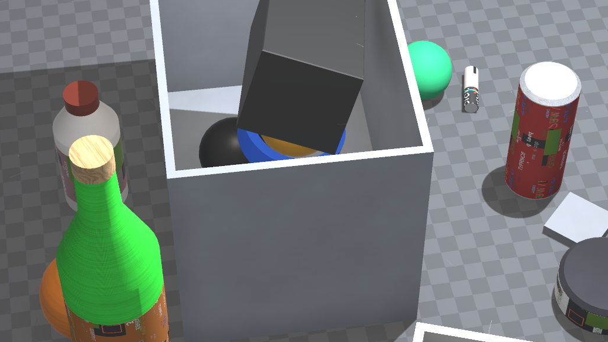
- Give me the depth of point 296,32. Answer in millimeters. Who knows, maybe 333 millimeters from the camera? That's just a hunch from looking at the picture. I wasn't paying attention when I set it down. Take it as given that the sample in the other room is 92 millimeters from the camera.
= 1186
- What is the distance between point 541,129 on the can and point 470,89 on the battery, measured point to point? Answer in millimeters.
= 160
